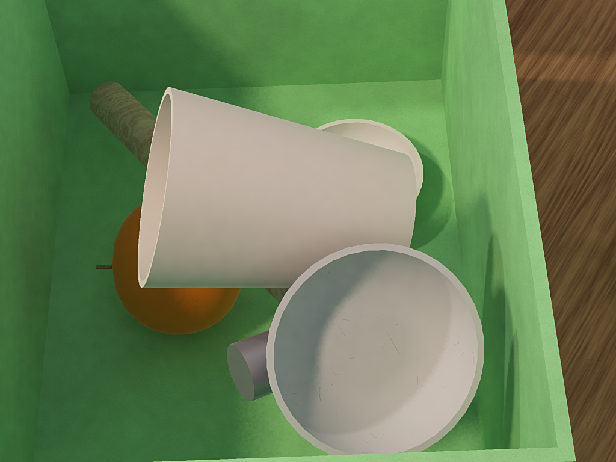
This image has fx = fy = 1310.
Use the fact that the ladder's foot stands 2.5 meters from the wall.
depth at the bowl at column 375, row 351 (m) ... 0.58
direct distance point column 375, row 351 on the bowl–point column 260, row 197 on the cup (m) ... 0.09
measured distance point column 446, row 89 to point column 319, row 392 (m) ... 0.32
